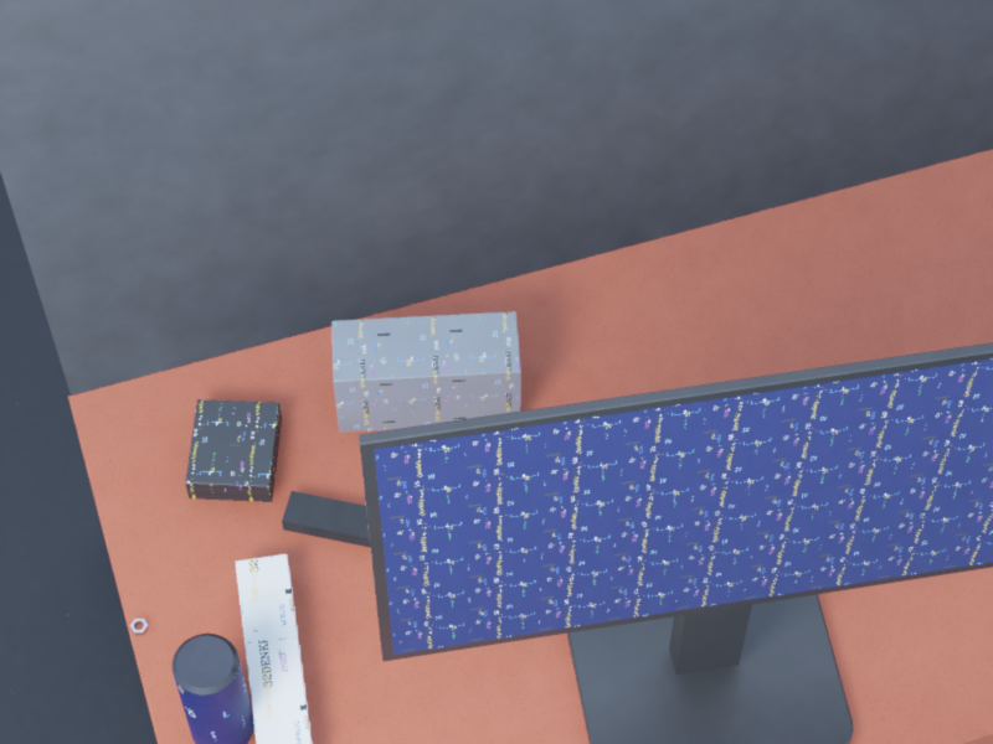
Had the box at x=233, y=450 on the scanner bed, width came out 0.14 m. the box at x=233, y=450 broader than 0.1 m Yes.
